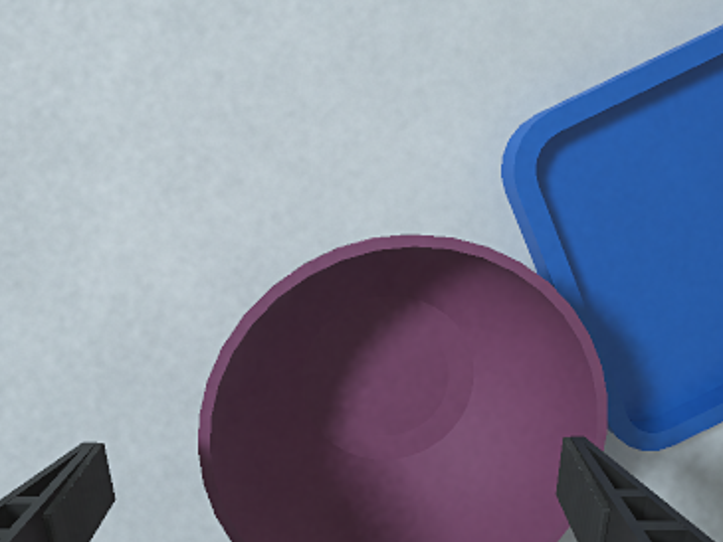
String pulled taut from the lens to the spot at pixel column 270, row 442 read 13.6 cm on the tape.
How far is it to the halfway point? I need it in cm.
6.8
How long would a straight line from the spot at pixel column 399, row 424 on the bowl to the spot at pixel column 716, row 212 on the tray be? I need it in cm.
10.4
